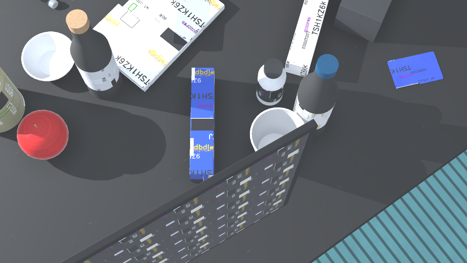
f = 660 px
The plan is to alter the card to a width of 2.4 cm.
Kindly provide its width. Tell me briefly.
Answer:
Approximately 5.3 cm.
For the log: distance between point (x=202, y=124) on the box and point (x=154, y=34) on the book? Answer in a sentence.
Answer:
I'd say 20 cm.
